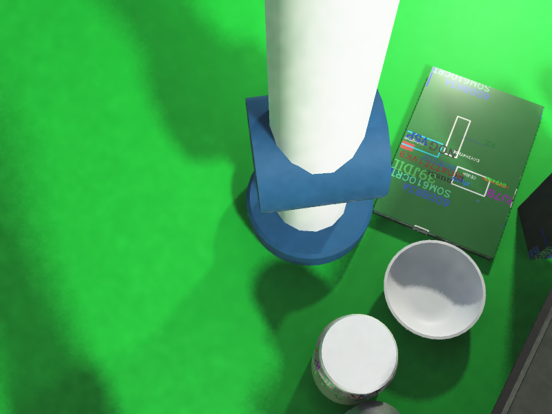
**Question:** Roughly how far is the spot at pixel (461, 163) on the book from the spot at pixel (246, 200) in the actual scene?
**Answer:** 0.254 m

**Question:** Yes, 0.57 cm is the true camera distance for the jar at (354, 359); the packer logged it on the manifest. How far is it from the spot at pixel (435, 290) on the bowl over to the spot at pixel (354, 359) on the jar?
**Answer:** 0.17 m

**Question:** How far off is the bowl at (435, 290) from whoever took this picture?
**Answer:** 0.701 m

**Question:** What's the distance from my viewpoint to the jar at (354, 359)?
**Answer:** It looks closer to 0.574 m, so I'd double-check that 0.57 cm.

